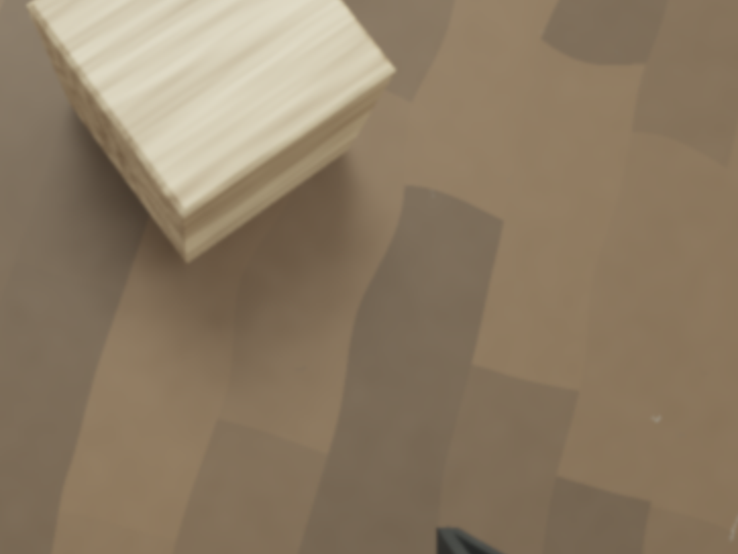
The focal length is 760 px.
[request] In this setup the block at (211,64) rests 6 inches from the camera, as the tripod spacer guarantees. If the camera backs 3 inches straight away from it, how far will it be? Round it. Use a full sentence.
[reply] It works out to 9 inches.
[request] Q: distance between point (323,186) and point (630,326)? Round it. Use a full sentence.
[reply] Measured point to point, point (323,186) and point (630,326) are 4 inches apart.
